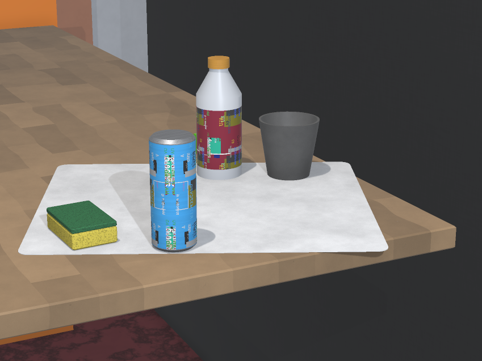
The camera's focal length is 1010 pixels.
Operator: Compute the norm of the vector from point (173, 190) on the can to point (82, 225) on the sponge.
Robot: 12.1 cm
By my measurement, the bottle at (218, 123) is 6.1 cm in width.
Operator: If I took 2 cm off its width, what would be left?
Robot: 4.1 cm
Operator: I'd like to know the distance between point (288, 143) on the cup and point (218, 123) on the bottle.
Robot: 9.8 cm
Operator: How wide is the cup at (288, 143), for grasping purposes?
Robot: 7 cm
